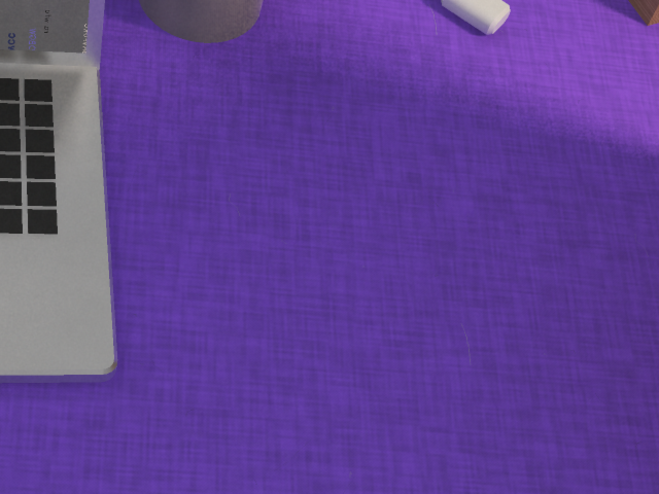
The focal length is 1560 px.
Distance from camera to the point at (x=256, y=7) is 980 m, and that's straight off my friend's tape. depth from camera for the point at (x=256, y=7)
Roughly 985 mm. The 980 m figure must have the wrong number or unit.
